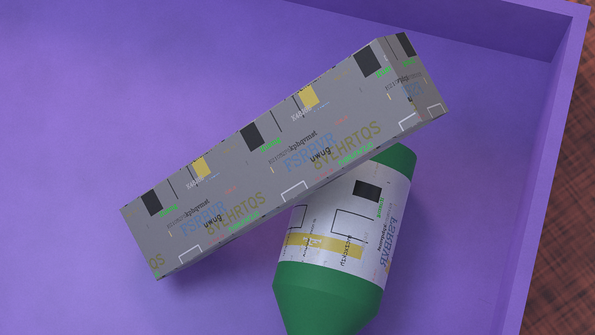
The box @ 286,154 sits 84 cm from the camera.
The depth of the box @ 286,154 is 84 cm.
